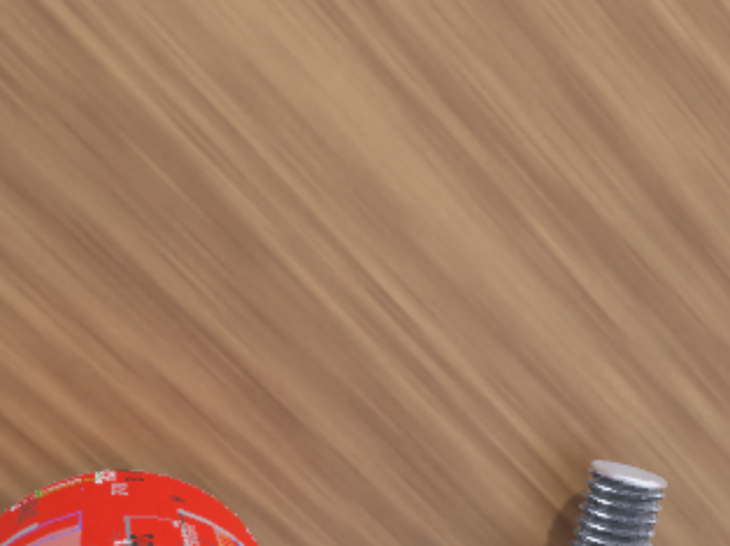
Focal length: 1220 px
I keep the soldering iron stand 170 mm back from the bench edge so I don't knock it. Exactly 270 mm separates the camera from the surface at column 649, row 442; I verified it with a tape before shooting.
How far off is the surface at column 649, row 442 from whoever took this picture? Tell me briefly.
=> The range from the camera to the surface at column 649, row 442 is 270 mm.
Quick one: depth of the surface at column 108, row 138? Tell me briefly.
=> The range from the camera to the surface at column 108, row 138 is 239 mm.
